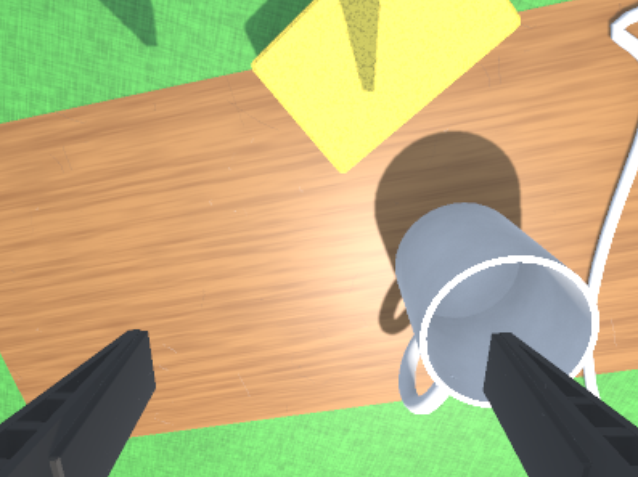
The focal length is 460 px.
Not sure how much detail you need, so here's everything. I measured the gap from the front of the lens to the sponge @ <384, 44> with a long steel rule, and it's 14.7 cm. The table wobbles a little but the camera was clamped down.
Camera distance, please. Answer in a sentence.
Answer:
The stated value is 14.7 cm.
